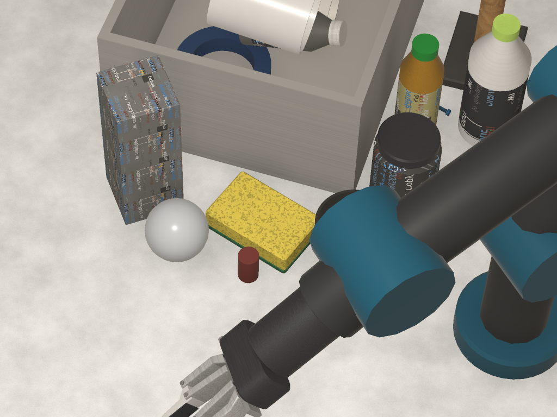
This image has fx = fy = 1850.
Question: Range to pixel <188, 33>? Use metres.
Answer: Approximately 2.24 m

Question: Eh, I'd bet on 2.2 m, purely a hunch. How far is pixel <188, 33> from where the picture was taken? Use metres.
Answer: Approximately 2.24 m

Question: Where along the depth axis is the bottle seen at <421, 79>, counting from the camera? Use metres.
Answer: Approximately 2.07 m

